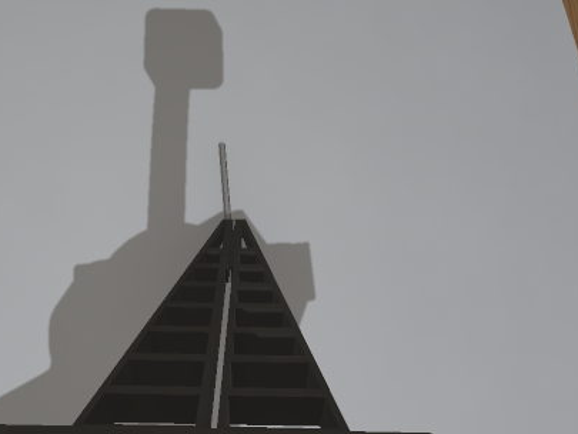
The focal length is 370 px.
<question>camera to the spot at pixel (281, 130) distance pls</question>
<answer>approx. 17.3 cm</answer>
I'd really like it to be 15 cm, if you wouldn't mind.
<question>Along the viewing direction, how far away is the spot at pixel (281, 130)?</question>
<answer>approx. 17.3 cm</answer>
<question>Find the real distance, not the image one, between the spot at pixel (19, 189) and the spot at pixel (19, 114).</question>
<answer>approx. 3.2 cm</answer>
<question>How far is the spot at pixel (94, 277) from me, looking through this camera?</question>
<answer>approx. 14.2 cm</answer>
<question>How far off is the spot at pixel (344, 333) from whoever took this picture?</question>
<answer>approx. 17 cm</answer>
